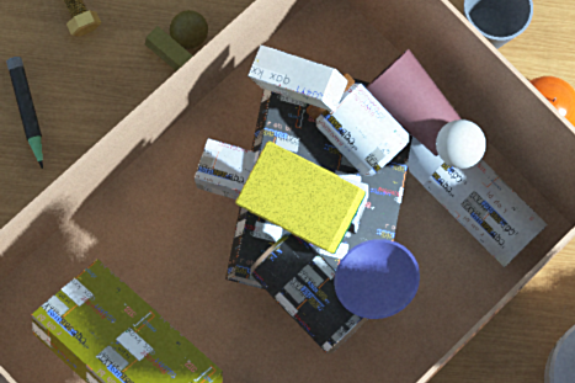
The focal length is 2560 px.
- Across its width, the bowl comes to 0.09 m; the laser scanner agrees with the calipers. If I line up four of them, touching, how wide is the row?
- 0.36 m
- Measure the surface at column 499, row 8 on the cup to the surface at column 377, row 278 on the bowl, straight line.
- 0.43 m
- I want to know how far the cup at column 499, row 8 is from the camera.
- 2.99 m
